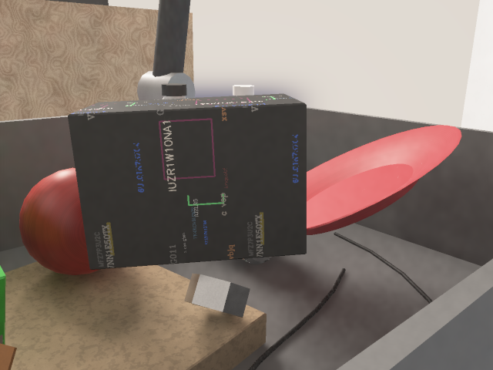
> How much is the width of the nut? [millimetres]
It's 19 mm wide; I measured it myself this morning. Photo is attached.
19 mm
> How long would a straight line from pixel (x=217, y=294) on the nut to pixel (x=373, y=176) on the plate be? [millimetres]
188 mm
